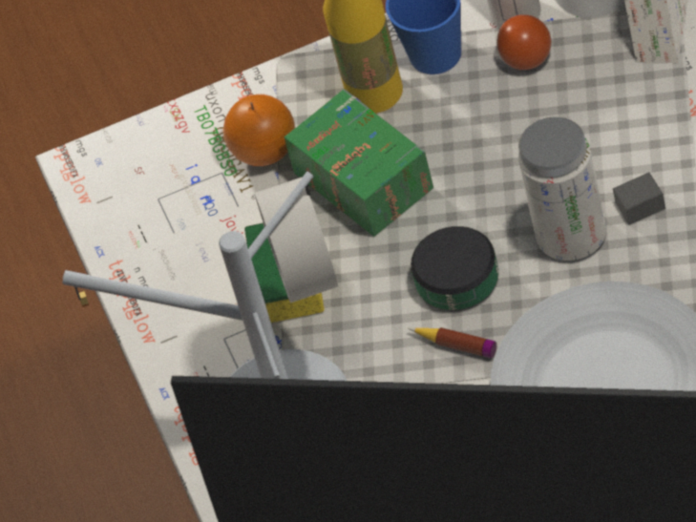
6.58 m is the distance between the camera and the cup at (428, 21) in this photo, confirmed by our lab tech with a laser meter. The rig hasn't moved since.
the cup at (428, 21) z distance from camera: 6.58 m
